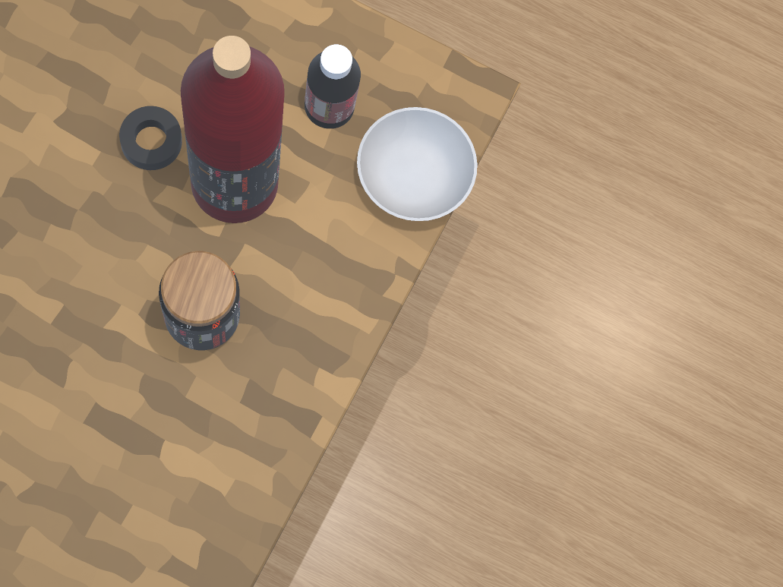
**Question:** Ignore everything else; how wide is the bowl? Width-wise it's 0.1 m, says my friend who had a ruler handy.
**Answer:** 0.1 m

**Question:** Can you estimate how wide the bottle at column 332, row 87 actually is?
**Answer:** 0.04 m

